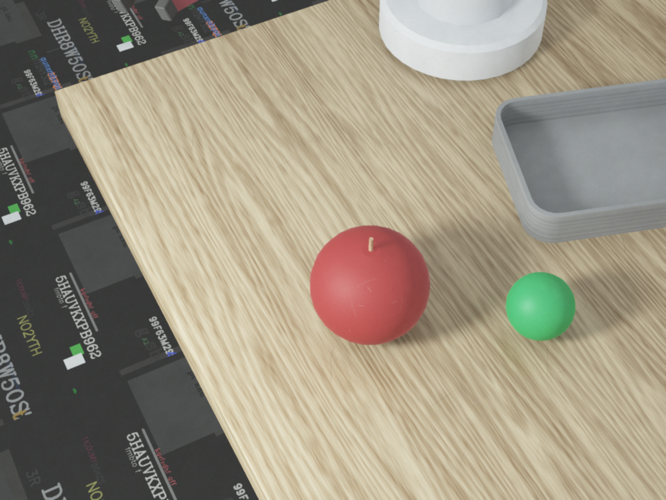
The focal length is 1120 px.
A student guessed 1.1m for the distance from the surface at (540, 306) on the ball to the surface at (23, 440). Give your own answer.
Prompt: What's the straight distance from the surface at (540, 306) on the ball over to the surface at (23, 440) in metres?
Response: 1.199 m.

